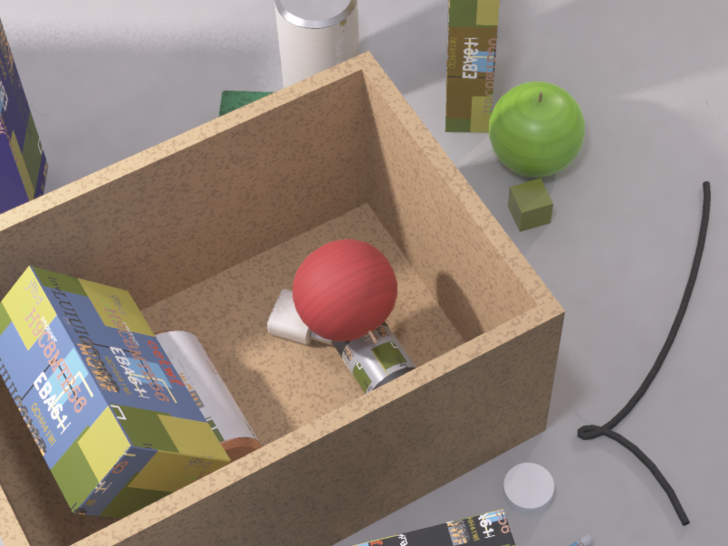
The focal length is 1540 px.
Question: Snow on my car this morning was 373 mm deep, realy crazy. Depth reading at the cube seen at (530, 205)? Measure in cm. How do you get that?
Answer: True span ≈ 3.4 cm
Endpoints: (510, 210), (550, 199)
Span in pixels = √((550 - 510)² + (210 - 199)²) = 41 px
Distance = focal length · true span / span in pixels = 1540 · 3.4 / 41 = 127.7 cm
